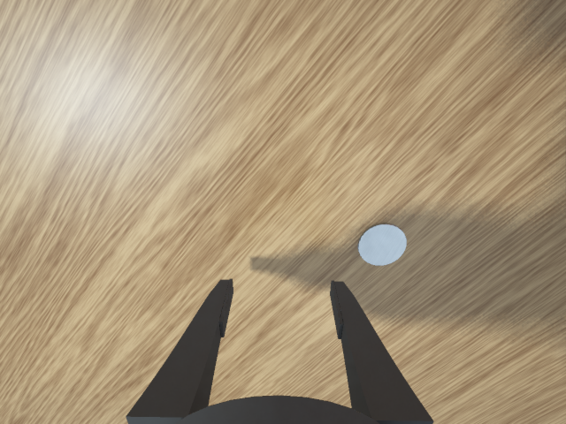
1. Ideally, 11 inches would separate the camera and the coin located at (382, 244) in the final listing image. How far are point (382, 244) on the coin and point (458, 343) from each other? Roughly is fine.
About 4 inches.
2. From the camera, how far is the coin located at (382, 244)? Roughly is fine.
About 6 inches.
